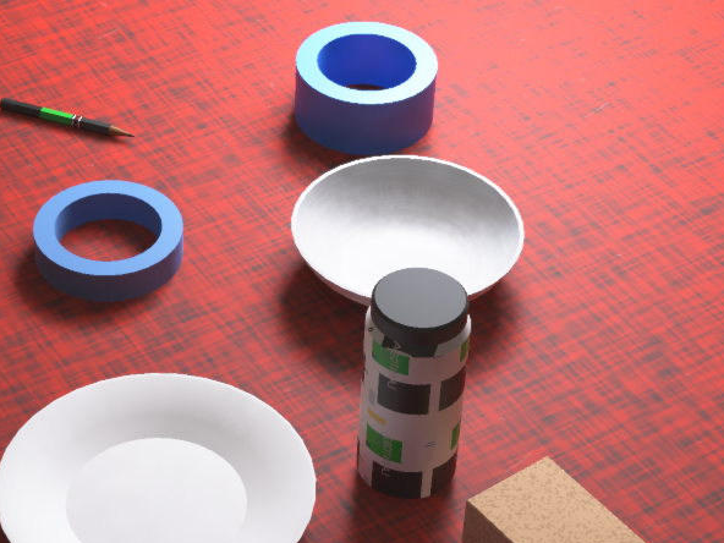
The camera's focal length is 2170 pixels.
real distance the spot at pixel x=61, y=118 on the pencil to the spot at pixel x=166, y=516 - 0.4 m.
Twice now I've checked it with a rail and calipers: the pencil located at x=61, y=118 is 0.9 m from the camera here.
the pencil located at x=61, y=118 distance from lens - 0.9 m.
